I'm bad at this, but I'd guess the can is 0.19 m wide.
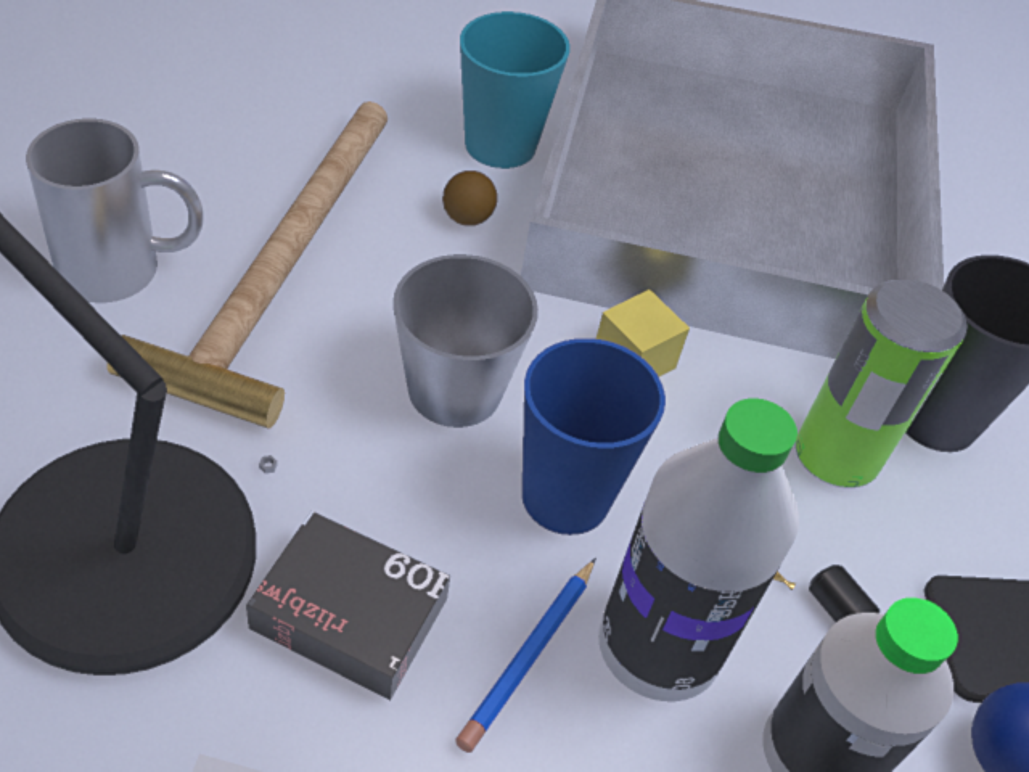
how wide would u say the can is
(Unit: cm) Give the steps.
Depth ~ 64.9 cm
Edges: (835, 362), (920, 405)
Apparent size = sqrt((920 - 835)**2 + (405 - 362)**2) = 95 px
Focal length ~ 1160 px
True size = depth * apparent size / focal length = 64.9 * 95 / 1160 = 5.3 cm
